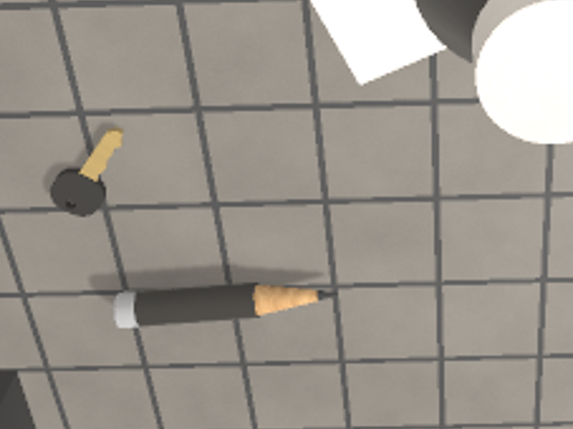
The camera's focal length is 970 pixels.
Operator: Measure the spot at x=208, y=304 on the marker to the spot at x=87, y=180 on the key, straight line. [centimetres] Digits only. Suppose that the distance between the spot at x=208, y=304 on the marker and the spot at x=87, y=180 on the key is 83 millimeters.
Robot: 8.3
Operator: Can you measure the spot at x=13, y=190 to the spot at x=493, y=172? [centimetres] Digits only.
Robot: 22.4
